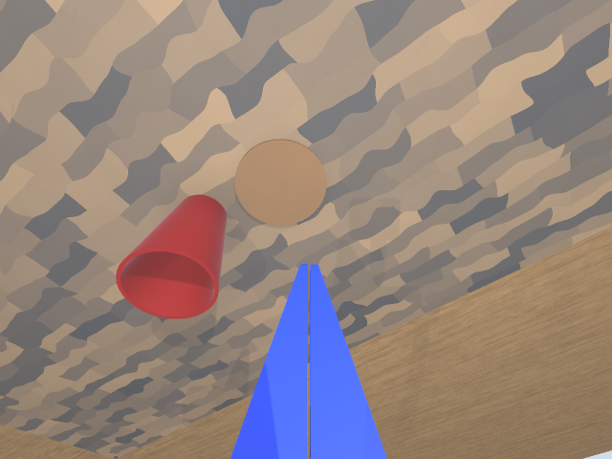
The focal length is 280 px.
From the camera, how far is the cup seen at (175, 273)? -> 25.7 cm
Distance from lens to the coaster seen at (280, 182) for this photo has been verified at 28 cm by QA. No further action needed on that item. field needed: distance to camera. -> 28 cm
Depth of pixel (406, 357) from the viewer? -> 160 cm
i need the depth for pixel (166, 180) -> 27.4 cm
